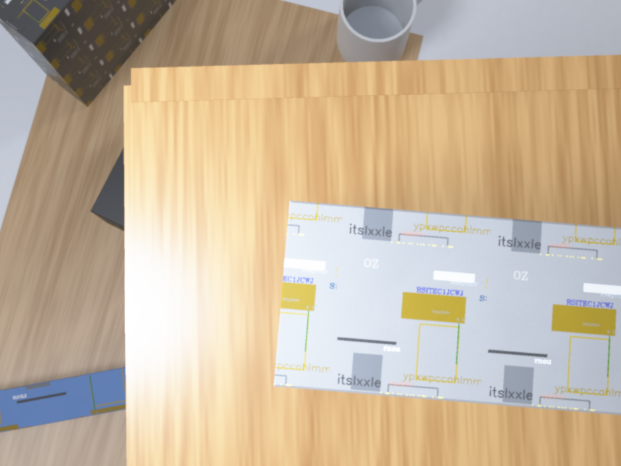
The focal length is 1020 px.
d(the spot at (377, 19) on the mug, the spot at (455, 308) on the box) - 781 millimeters
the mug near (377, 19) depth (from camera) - 1117 millimeters
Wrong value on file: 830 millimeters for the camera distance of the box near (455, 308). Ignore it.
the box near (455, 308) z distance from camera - 381 millimeters
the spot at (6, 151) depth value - 1103 millimeters
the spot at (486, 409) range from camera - 451 millimeters
